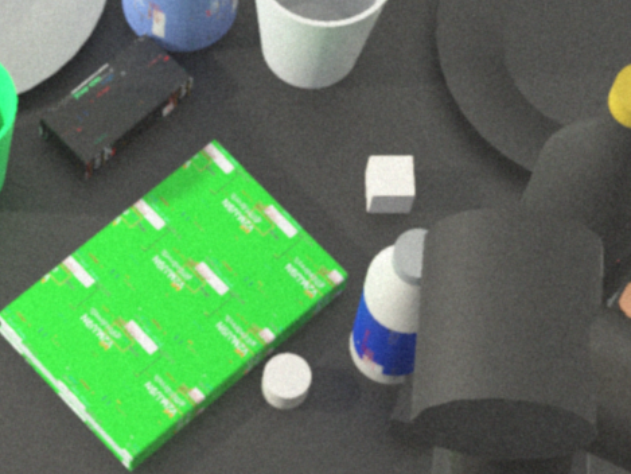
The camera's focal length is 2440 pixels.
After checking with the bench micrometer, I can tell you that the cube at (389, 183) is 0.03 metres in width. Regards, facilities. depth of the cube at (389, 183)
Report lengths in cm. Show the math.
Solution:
Actual size = 3.0 cm (your figure)
Opposite edges: (366, 184), (413, 184)
Size in the image = 413 − 366 = 47 px
Depth = focal length × actual size / size in the image = 2440 × 3.0 / 47 = 155.7 cm
